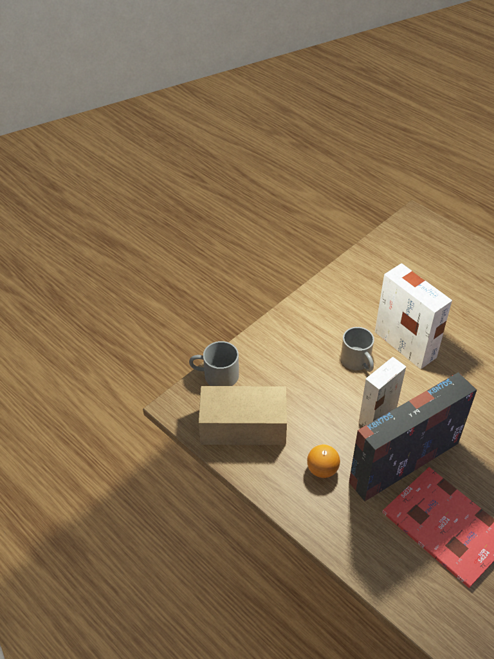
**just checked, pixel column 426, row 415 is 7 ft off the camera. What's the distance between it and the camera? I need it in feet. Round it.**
That's given as 7 ft.

